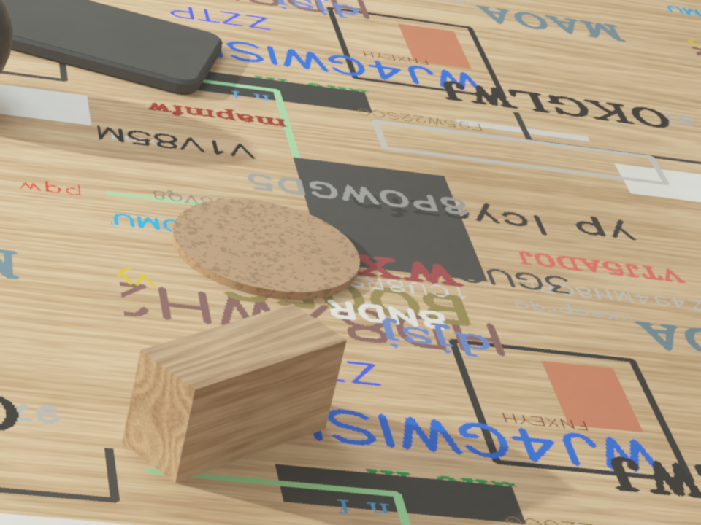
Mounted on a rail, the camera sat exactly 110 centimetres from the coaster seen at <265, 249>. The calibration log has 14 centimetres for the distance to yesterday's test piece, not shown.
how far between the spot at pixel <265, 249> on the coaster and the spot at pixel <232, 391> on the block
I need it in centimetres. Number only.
18.7
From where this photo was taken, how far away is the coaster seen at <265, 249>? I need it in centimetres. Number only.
110
